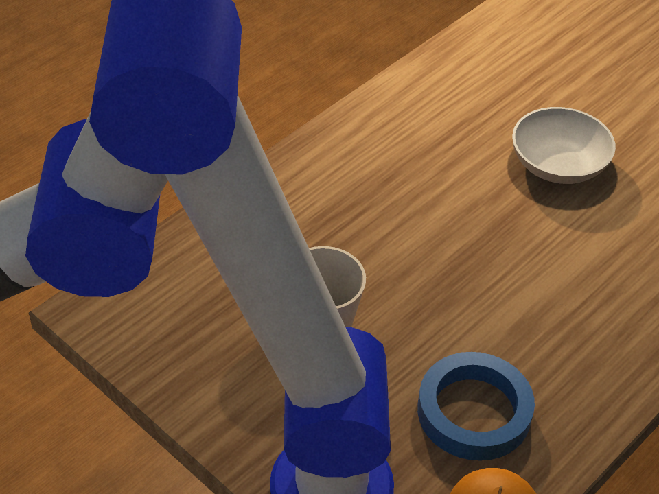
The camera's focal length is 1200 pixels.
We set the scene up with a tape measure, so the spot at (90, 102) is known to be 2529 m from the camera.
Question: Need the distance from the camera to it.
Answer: It looks closer to 2529 mm, so I'd double-check that 2529 m.

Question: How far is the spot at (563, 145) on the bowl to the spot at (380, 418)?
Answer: 580 mm

